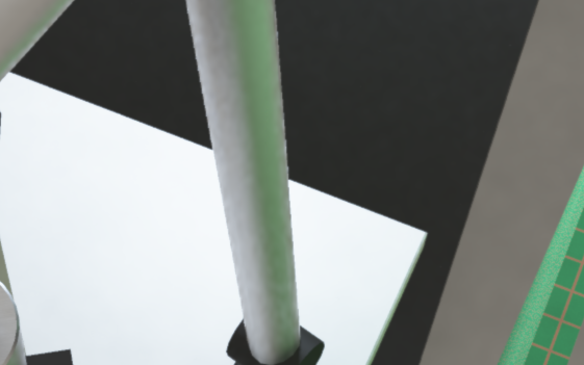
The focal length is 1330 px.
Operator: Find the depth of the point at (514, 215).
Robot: The depth of the point at (514, 215) is 226.6 cm.
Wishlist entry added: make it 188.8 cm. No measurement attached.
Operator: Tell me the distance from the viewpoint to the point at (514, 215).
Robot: The range from the camera to the point at (514, 215) is 226.6 cm.
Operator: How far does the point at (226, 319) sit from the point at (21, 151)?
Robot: The direct distance between the point at (21, 151) and the point at (226, 319) works out to 27.2 cm.
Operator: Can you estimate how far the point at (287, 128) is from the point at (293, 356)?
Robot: The 3D distance between the point at (293, 356) and the point at (287, 128) comes to 67.5 cm.
